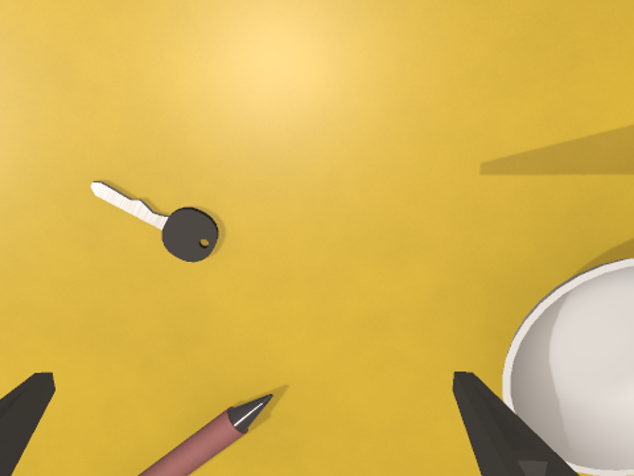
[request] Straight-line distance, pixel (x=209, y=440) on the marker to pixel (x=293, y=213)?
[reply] approximately 108 mm
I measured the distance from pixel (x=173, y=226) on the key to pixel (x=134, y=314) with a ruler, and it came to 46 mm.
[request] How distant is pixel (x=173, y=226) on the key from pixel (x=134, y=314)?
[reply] 46 mm
